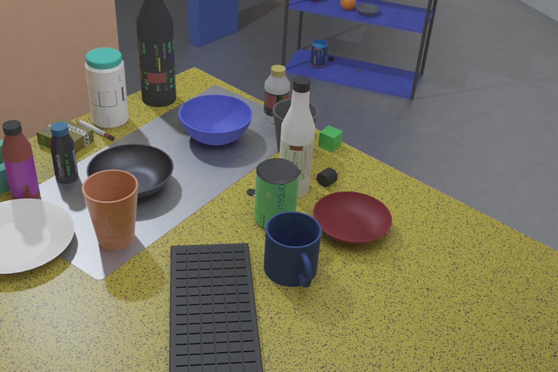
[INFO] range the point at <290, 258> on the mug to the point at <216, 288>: 12.5 cm.
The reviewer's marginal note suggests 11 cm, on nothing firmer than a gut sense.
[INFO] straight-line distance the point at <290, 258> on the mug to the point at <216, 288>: 12.5 cm.
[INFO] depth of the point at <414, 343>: 106.3 cm.
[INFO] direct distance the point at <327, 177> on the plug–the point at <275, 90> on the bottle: 25.1 cm.
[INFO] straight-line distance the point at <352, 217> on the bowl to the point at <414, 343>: 29.5 cm.
